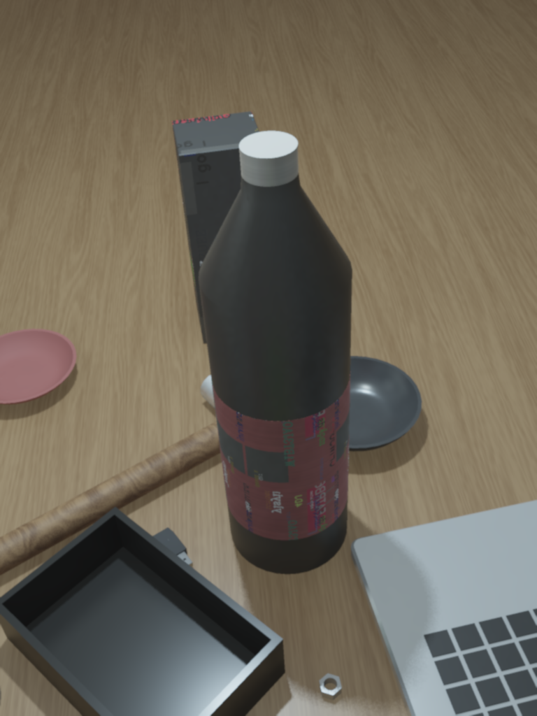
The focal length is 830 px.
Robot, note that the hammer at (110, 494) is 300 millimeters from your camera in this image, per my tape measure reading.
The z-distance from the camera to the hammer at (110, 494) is 300 millimeters.
